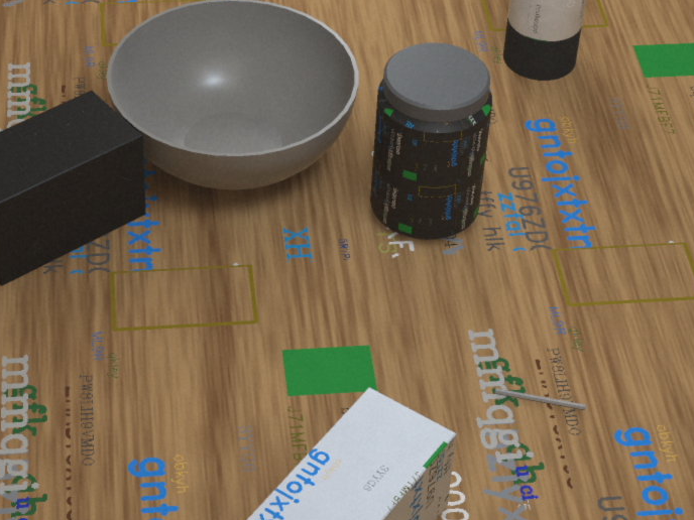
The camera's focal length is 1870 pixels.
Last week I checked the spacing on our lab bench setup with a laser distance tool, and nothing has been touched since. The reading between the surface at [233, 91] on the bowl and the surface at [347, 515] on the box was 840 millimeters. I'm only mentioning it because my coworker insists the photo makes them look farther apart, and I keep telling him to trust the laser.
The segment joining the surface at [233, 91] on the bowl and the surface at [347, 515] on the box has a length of 840 millimeters.
